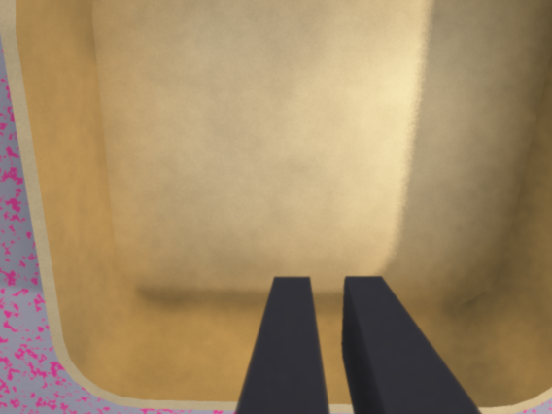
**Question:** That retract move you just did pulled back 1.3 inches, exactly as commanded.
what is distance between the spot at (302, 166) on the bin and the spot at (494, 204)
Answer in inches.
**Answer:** 4.4 inches.

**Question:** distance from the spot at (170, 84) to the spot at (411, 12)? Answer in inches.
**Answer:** 5 inches.

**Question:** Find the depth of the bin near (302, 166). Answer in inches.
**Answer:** 11.3 inches.

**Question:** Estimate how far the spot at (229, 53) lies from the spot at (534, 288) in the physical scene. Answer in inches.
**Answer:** 7.9 inches.

